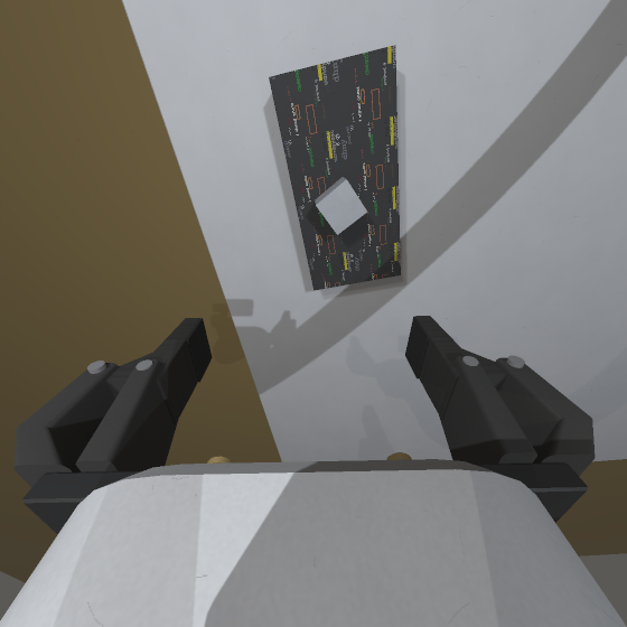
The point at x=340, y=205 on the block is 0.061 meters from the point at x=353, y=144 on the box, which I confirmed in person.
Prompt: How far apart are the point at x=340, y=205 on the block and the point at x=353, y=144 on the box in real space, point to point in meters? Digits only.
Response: 0.061

